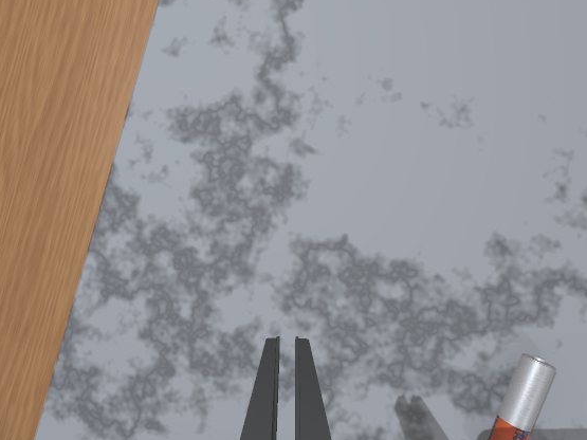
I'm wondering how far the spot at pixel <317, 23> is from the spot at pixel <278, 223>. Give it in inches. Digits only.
3.9
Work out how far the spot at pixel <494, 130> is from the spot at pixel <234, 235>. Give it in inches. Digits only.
5.2
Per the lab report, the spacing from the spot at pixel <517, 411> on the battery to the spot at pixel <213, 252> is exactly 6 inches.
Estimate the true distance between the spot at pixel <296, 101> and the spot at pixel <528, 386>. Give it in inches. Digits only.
6.4
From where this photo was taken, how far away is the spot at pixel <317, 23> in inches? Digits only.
9.2
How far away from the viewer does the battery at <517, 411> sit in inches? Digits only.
8.3
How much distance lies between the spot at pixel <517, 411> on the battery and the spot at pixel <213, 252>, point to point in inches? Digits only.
6
